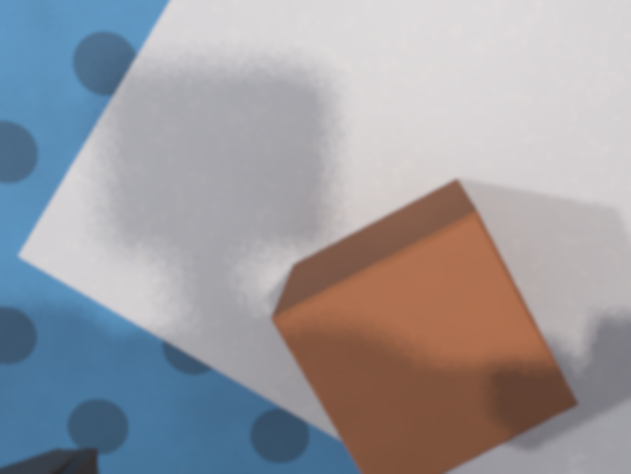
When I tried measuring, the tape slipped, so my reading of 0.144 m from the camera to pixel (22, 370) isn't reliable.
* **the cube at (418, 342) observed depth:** 0.212 m
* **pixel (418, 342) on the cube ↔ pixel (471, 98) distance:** 0.084 m
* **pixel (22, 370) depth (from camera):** 0.285 m
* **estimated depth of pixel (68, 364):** 0.283 m
